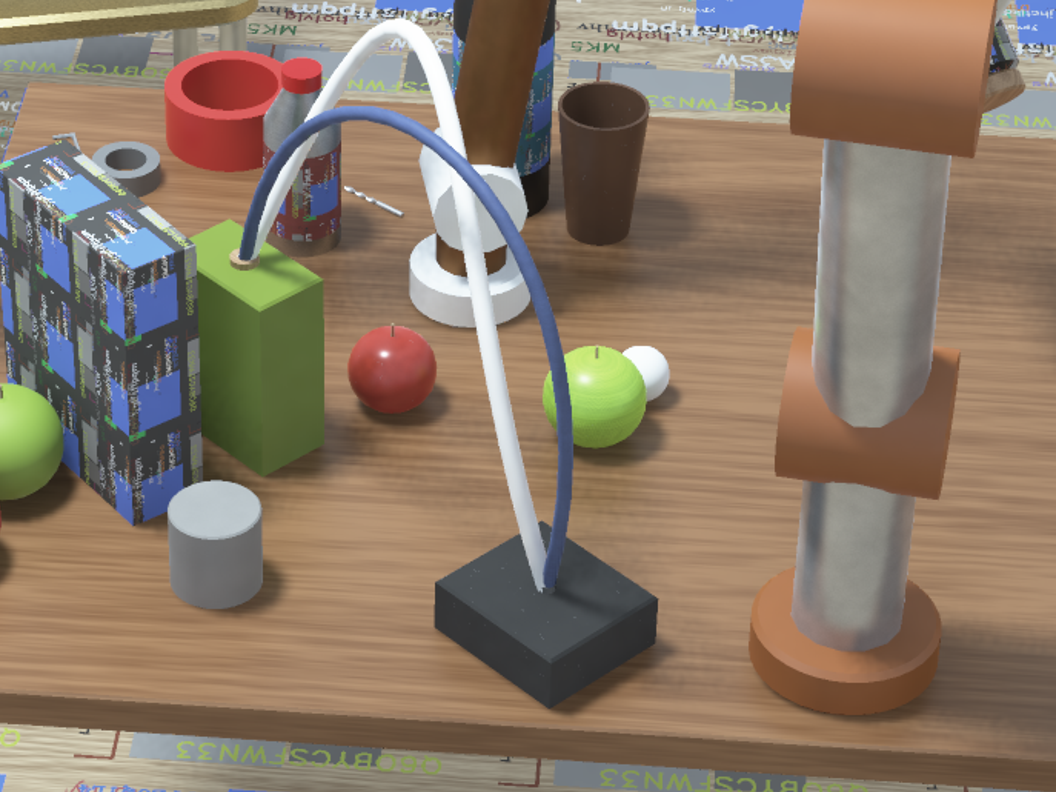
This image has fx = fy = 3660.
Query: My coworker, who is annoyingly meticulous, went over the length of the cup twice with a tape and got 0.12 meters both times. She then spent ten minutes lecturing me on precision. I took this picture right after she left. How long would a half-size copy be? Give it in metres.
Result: Going by the figure you gave, it's 0.06 m.
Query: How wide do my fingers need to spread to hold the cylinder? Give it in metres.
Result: 0.06 m
